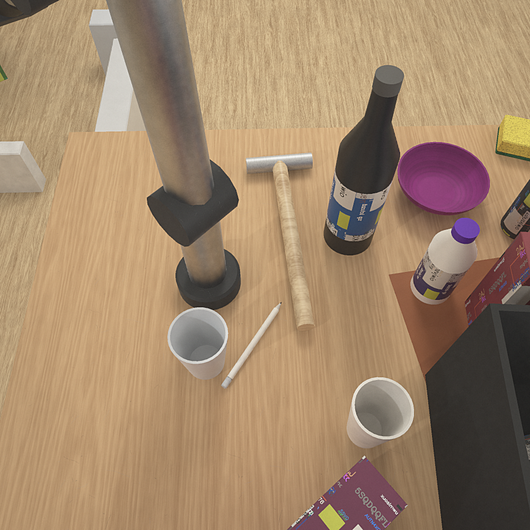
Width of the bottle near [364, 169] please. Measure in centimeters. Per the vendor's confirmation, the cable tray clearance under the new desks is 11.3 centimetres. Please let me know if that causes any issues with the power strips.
around 7.3 centimetres
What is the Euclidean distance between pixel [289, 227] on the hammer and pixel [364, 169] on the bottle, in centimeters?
around 18.8 centimetres
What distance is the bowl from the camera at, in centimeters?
around 82.8 centimetres
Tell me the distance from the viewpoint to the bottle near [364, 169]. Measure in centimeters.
around 59.2 centimetres
